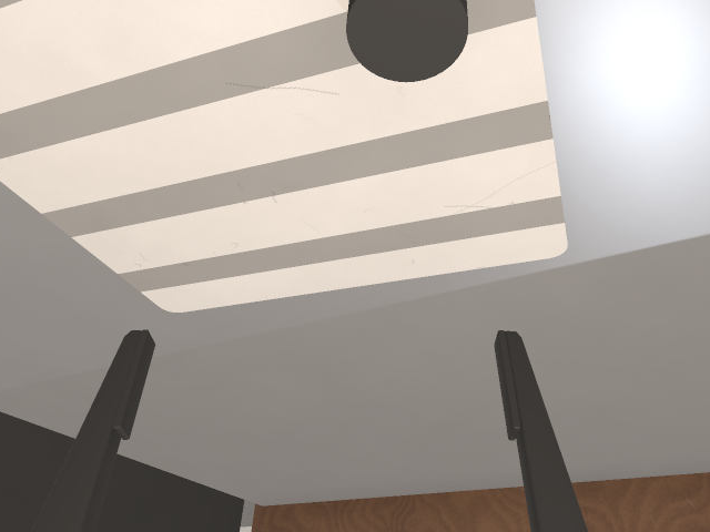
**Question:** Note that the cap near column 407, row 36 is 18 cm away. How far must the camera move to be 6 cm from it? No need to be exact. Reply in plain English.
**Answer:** That comes to 12 cm.

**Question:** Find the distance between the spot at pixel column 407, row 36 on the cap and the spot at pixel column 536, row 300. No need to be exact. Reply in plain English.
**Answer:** In the real scene, the spot at pixel column 407, row 36 on the cap and the spot at pixel column 536, row 300 are separated by 20 cm, point to point.

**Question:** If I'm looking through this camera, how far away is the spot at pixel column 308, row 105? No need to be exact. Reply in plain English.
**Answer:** Seen from the camera, the spot at pixel column 308, row 105 lies at a depth of 23 cm.

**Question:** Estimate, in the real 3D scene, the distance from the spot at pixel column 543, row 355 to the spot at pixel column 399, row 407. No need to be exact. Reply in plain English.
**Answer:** Between the spot at pixel column 543, row 355 and the spot at pixel column 399, row 407, the distance is 14 cm.

